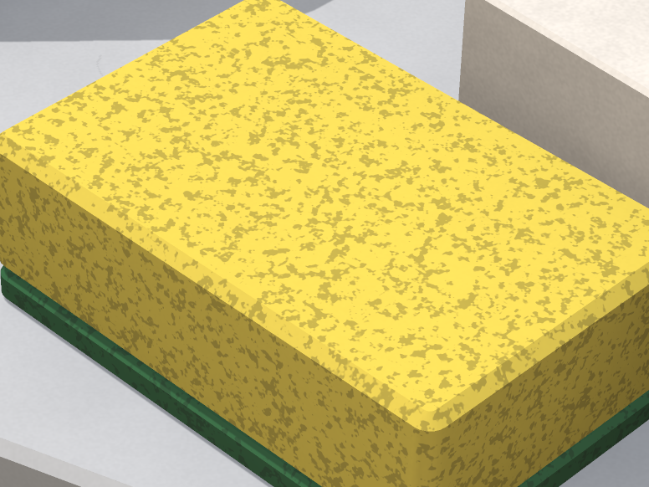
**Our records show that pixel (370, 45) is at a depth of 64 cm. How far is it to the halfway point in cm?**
32 cm

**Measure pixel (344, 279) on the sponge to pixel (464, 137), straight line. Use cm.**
5.1 cm

